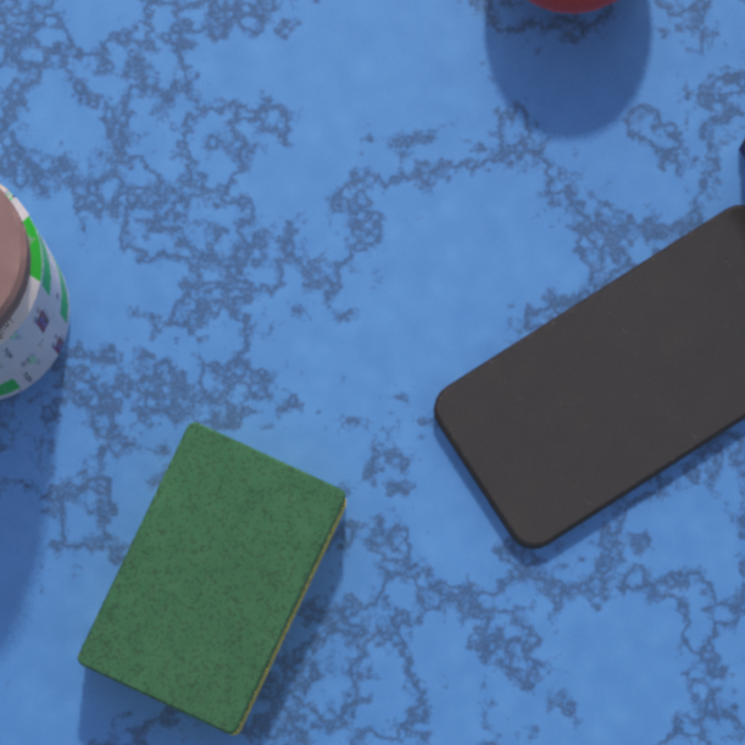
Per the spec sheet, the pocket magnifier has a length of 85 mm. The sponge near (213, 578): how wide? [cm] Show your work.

Depth: about 89.7 cm
Opposite edges: (133, 540), (294, 616)
Size in the image = sqrt((294 - 133)^2 + (616 - 540)^2) = 178 px
Focal length: about 2230 px
Real size = depth * size in the image / focal length = 89.7 * 178 / 2230 = 7.2 cm
